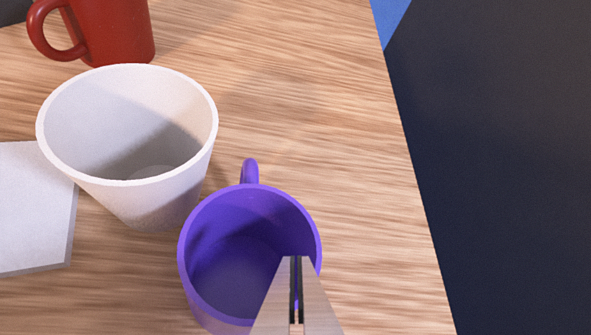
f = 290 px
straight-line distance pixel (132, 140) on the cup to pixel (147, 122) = 0.7 in
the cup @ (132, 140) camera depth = 8.4 in
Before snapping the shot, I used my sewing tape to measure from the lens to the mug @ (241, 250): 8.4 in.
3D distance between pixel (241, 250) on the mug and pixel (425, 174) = 17.8 in
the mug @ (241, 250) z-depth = 8.4 in
